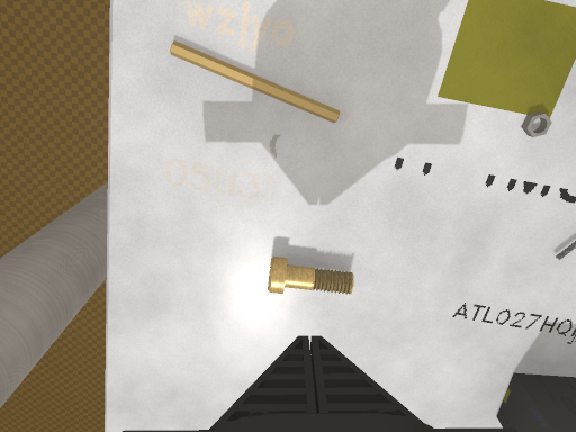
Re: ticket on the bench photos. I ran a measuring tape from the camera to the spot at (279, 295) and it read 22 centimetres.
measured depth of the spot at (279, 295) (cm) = 22
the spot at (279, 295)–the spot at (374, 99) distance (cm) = 11.4
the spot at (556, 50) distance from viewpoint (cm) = 17.1
